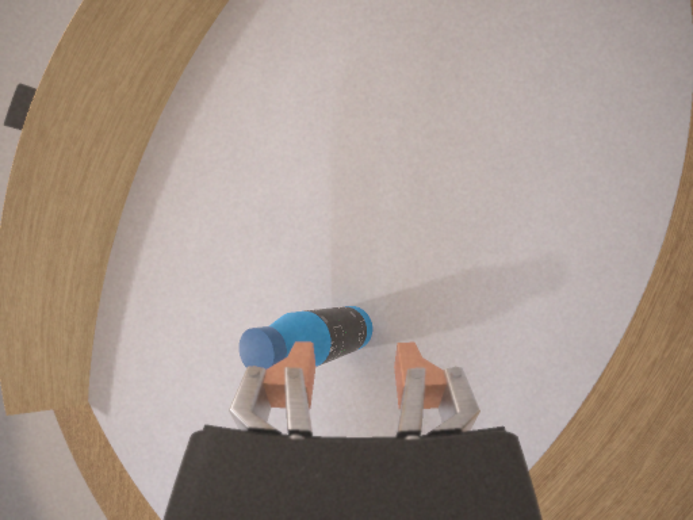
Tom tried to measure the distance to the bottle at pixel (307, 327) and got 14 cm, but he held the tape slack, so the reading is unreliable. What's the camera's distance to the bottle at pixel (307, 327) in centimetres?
21.9
